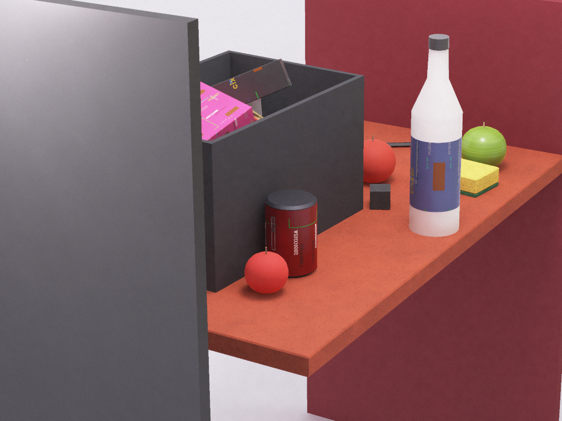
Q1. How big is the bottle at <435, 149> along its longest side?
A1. Around 0.31 m.

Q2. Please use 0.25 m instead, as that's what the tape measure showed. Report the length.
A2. 0.25 m.

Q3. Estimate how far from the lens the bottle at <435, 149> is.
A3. Around 1.84 m.

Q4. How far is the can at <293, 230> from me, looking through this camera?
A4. Around 1.75 m.

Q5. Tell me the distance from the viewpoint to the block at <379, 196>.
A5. Around 1.96 m.

